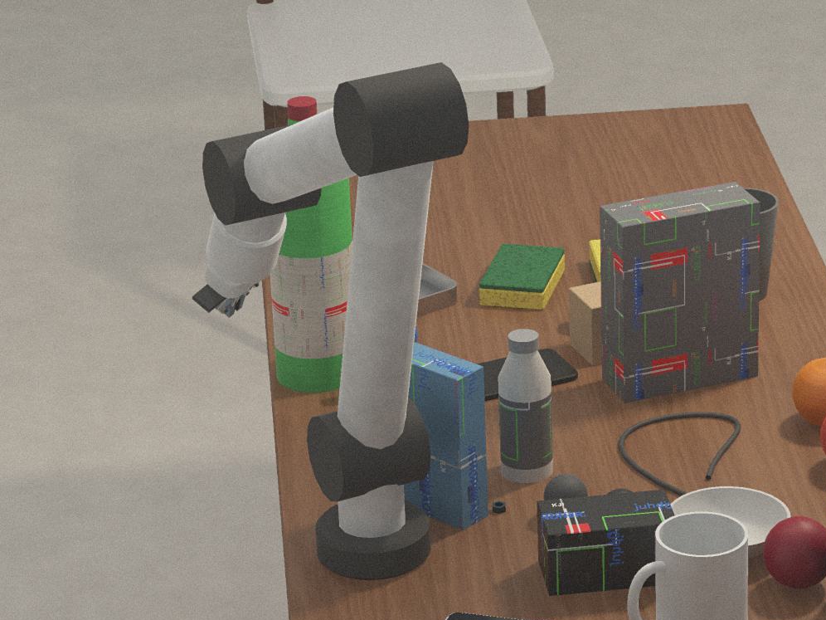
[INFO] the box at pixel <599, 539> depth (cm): 287
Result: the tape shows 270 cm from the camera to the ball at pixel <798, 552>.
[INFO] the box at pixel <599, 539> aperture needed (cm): 10
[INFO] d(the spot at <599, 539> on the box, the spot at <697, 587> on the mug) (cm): 15
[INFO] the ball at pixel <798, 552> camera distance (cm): 270
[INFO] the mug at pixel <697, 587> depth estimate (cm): 260
